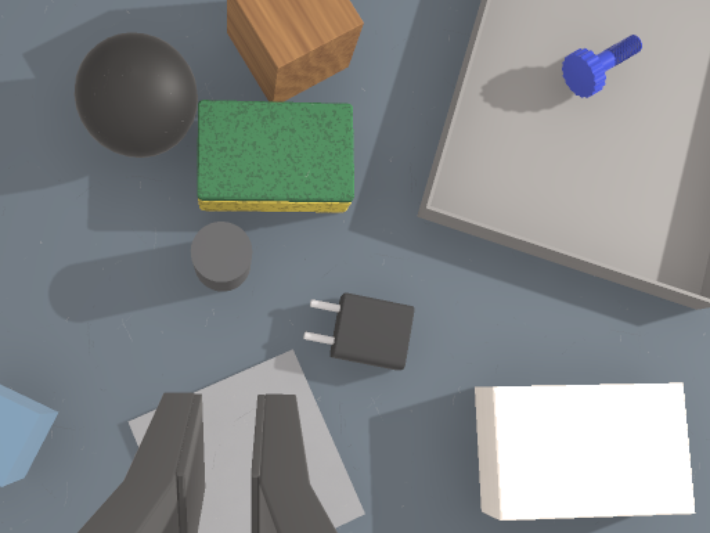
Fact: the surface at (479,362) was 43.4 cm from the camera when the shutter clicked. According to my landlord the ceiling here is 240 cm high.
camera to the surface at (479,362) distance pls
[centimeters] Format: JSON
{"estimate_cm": 43.4}

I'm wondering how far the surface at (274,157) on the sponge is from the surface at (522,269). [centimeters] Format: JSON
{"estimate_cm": 16.5}

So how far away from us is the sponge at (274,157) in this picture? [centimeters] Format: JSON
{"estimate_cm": 40.4}

